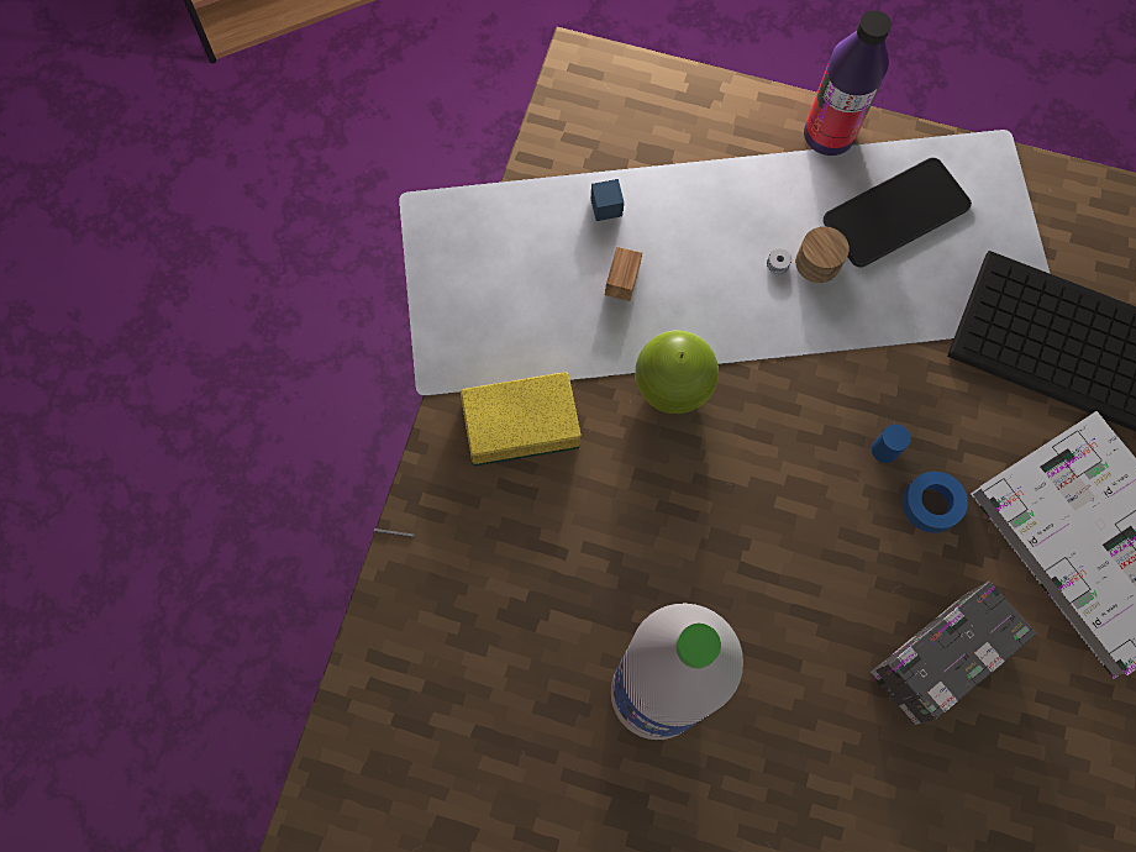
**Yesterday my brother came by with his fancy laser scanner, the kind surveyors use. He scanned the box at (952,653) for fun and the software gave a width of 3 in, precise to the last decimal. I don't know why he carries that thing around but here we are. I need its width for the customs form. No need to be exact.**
Based on your figure, 3 in.

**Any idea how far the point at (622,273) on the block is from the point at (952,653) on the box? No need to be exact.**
22 in

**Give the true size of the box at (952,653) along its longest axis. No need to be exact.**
6 in.

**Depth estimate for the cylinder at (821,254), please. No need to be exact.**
The camera is 53 in from the cylinder at (821,254).

